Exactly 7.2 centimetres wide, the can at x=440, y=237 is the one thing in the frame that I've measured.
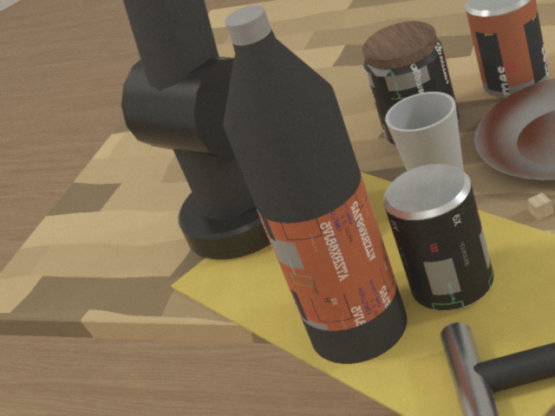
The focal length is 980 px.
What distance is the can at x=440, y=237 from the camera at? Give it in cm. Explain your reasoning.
Actual span = 7.2 cm (as stated)
Opposite edges: (397, 248), (481, 227)
Apparent span = √((481 − 397)² + (248 − 227)²) = 87 px
Distance = focal length × actual span ÷ apparent span = 980 × 7.2 ÷ 87 = 81.1 cm
